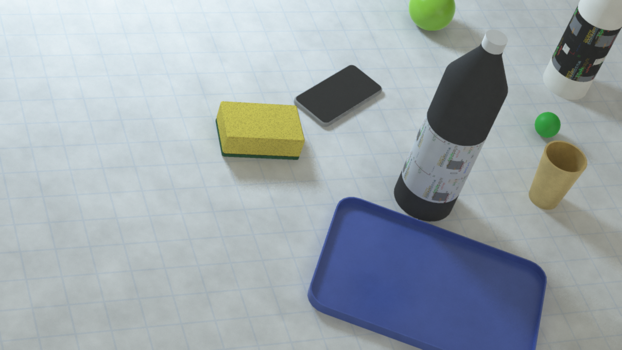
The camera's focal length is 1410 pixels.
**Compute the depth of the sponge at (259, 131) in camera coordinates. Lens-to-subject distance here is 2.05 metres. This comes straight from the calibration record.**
2.05 metres.

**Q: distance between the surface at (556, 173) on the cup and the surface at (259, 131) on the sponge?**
Roughly 0.45 metres.

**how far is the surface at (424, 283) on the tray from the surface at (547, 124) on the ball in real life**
Roughly 0.41 metres.

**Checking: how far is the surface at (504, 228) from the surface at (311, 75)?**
Roughly 0.39 metres.

